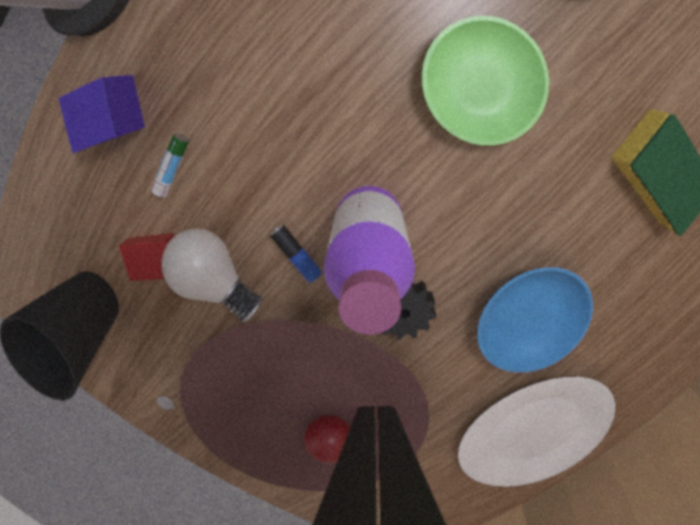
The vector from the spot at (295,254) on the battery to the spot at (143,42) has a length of 0.21 m.
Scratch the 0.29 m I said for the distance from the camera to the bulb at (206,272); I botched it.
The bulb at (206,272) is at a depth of 0.28 m.
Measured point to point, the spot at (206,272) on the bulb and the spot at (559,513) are 0.58 m apart.
